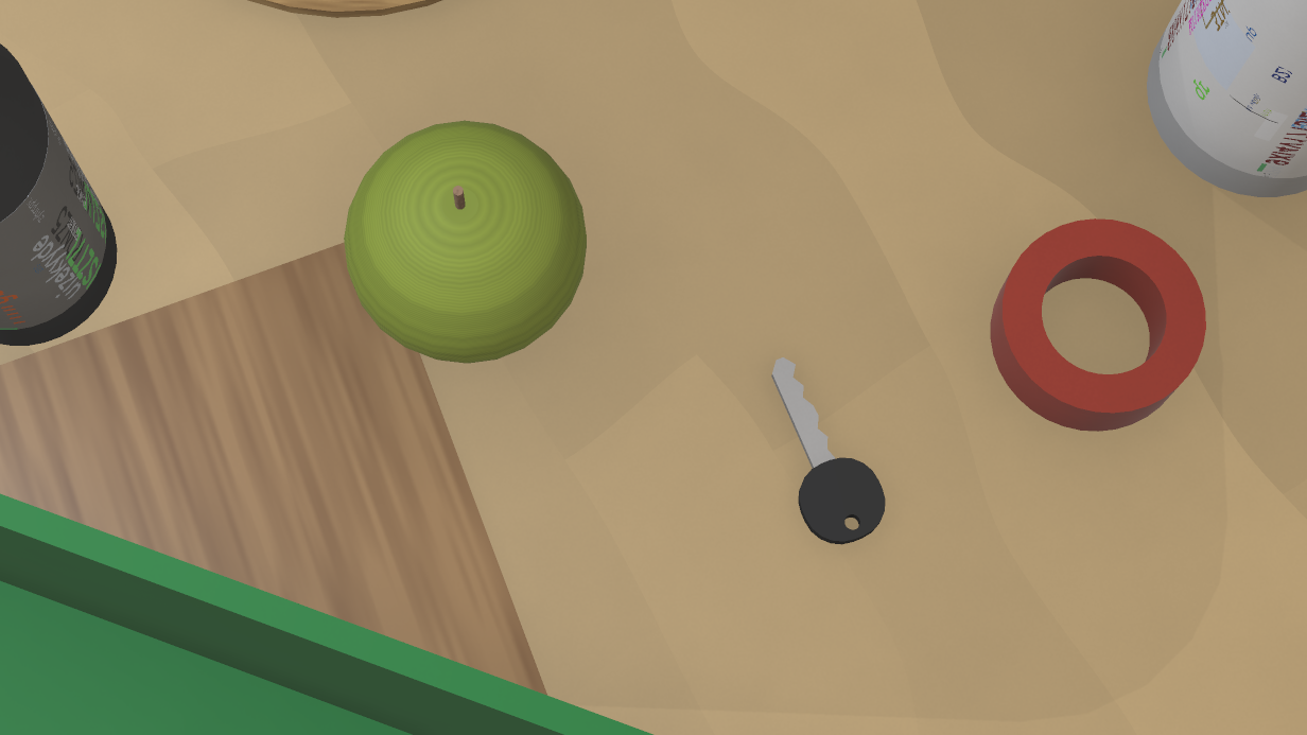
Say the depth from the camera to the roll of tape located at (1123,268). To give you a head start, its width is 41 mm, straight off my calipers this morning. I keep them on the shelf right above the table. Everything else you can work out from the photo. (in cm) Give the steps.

Real size = 4.1 cm, as given
Edges: (1020, 255), (1173, 393)
Size in the image = √((1173 − 1020)² + (393 − 255)²) = 206 px
Focal length ≈ 2370 px
Distance = focal length × real size / size in the image = 2370 × 4.1 / 206 = 47.2 cm
